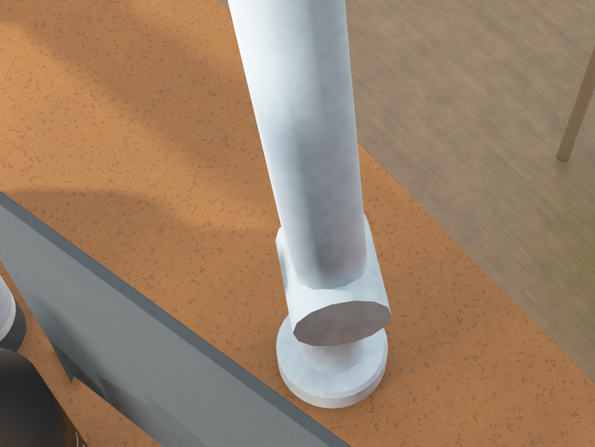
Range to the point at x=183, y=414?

26 inches

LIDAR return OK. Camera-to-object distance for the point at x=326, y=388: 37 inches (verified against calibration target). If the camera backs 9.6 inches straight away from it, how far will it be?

46.6 inches

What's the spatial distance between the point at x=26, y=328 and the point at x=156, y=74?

14.1 inches

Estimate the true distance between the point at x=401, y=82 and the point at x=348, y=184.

59 inches

